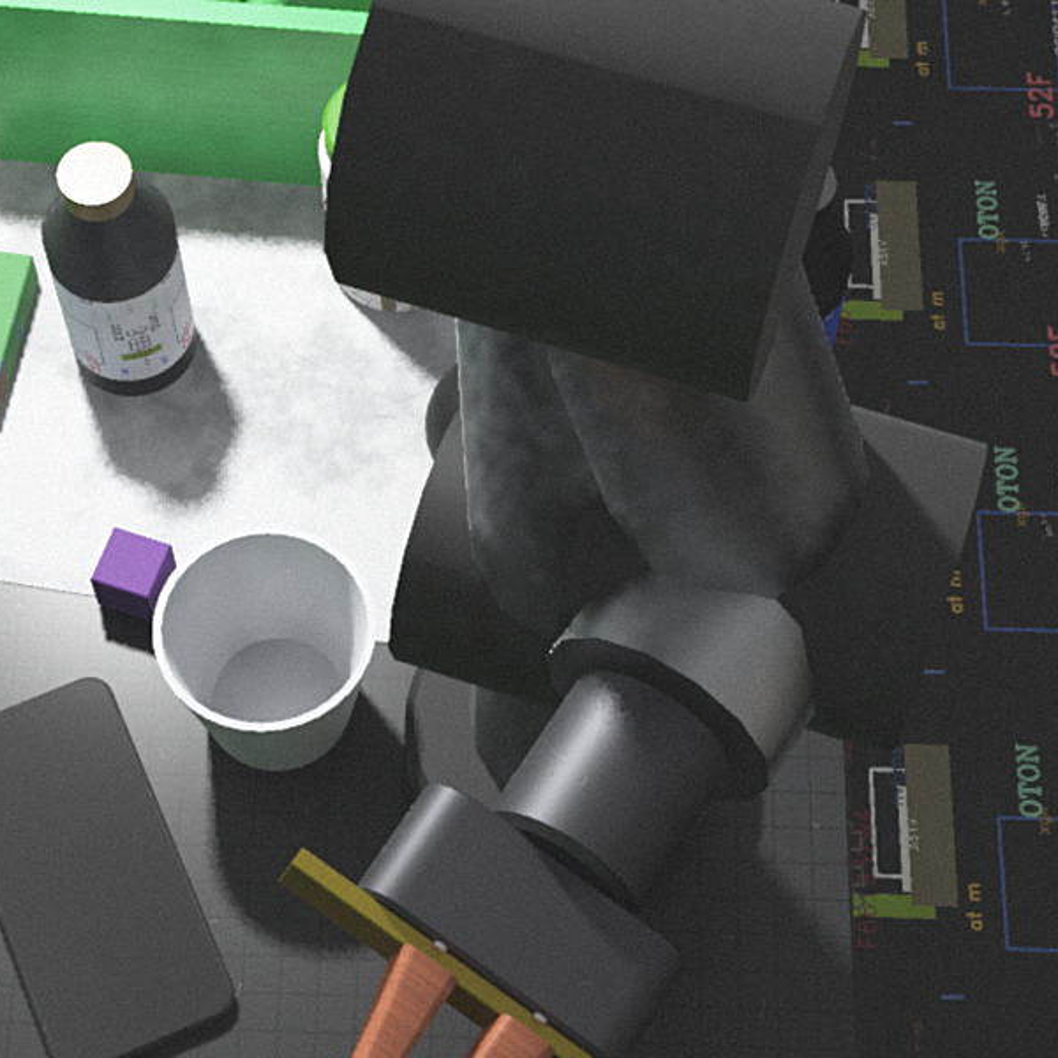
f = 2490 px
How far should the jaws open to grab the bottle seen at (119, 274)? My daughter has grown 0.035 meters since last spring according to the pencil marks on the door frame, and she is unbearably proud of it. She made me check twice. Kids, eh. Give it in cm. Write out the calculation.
Distance ≈ 105.6 cm
Endpoints: (53, 285), (181, 253)
Apparent size = sqrt((181 - 53)^2 + (285 - 253)^2) = 132 px
True size = distance * apparent size / focal length = 105.6 * 132 / 2490 = 5.6 cm
